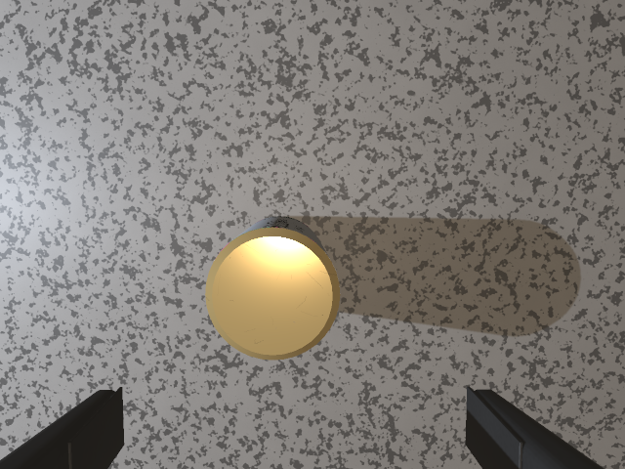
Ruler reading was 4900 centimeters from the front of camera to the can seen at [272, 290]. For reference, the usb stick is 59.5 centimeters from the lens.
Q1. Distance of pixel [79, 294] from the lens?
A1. 33.1 centimeters.

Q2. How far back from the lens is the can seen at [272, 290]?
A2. I think there's been a mix-up: it looks like 21.4 centimeters, not 4900 centimeters.

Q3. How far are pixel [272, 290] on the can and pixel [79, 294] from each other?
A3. 19.7 centimeters.

